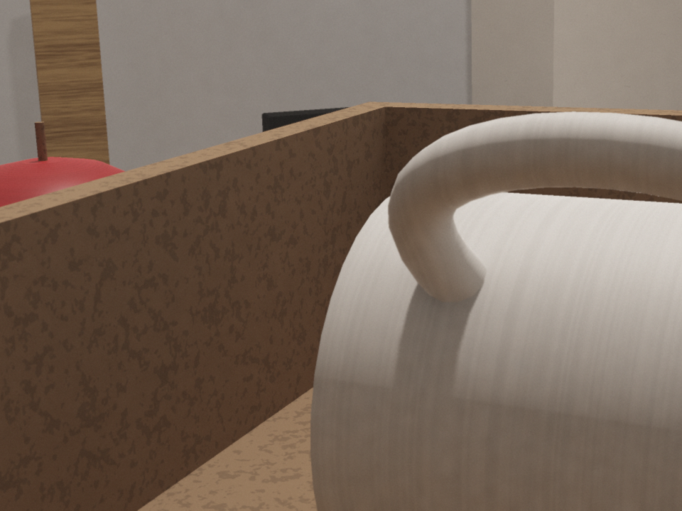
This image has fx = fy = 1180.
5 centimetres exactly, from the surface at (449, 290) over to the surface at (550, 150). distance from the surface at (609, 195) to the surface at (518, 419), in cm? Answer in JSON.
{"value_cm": 21.2}
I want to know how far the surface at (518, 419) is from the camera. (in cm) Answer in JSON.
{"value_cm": 22.3}
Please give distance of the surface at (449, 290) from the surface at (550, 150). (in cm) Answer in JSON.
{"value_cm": 5}
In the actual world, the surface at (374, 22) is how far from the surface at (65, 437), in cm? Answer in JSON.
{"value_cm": 440}
